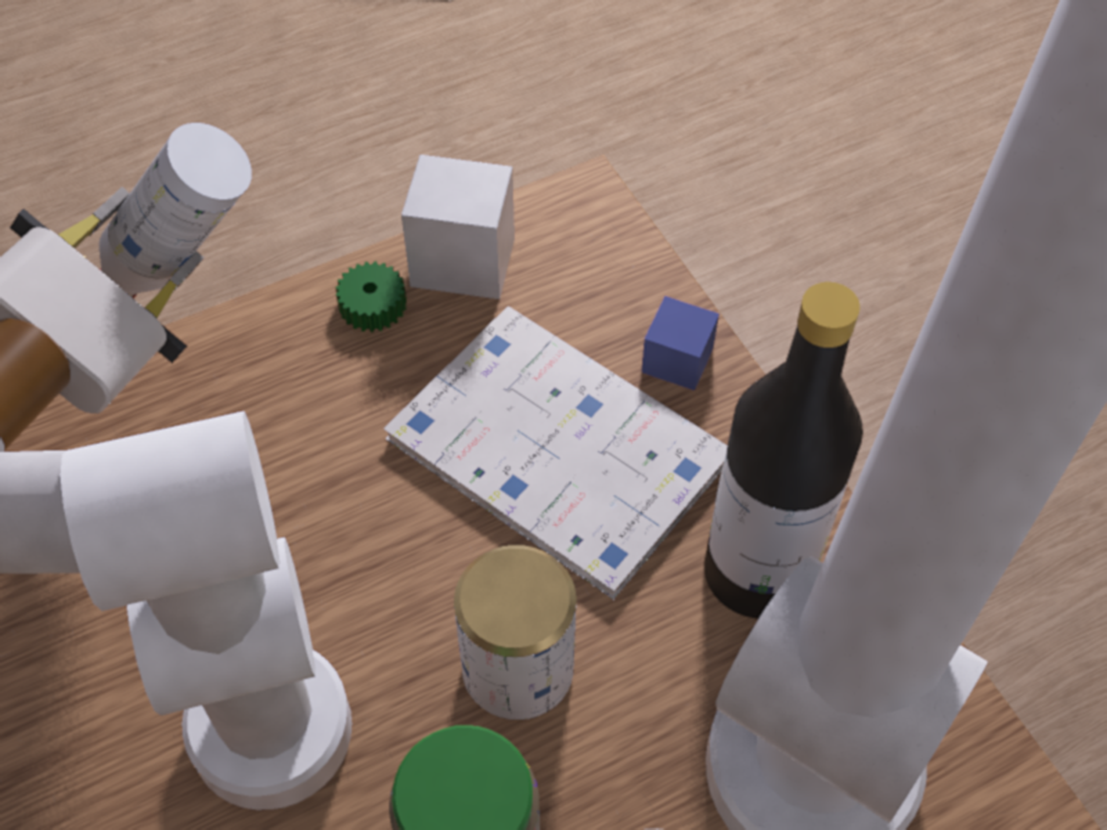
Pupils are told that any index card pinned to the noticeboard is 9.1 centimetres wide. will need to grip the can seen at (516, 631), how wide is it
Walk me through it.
Distance: about 84.1 cm
Edges: (457, 632), (574, 632)
Size in pixels = 574 - 457 = 117 px
Focal length: about 1410 px
True size = distance * size in pixels / focal length = 84.1 * 117 / 1410 = 7.0 cm
